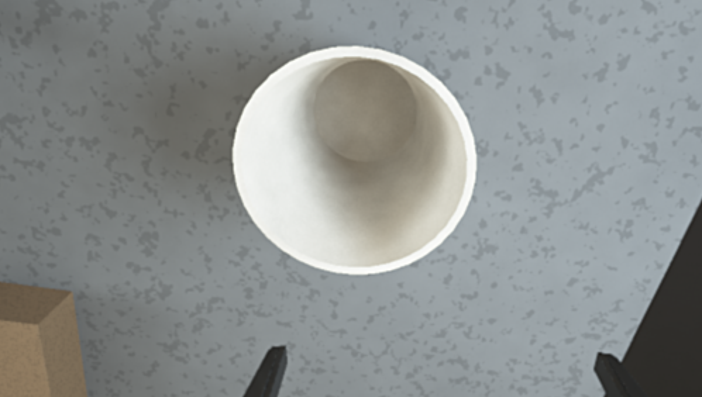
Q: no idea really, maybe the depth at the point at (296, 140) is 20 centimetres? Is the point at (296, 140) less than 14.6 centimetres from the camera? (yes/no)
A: No
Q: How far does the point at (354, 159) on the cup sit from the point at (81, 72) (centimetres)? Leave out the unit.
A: 15.3
